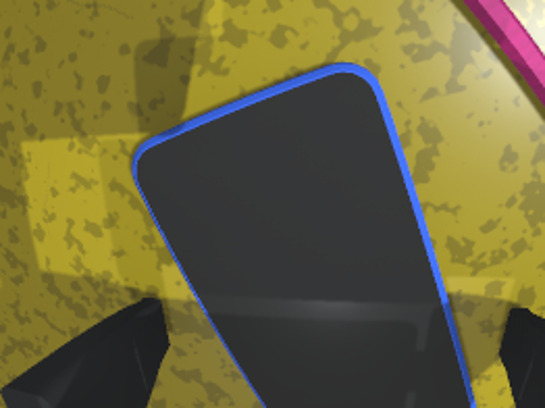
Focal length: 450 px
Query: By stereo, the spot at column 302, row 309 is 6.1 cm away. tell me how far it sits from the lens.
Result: The distance from the camera to the spot at column 302, row 309 is 6.1 cm.
